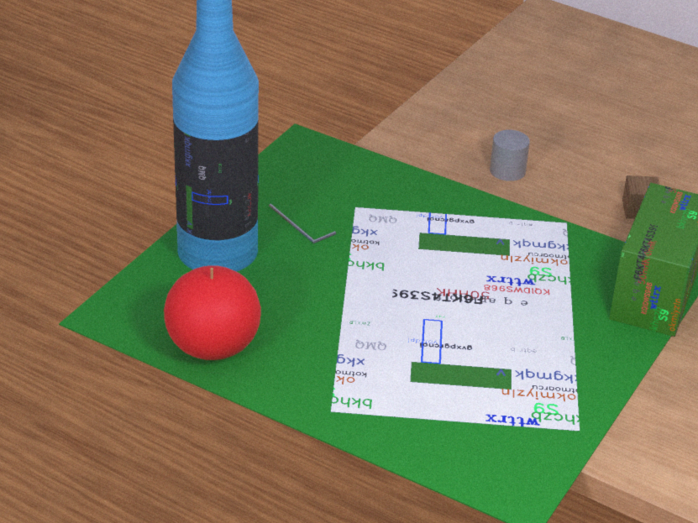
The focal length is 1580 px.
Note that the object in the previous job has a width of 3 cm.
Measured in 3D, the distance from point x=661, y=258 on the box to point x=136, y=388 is 111 cm.
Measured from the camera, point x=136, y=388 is 231 cm away.
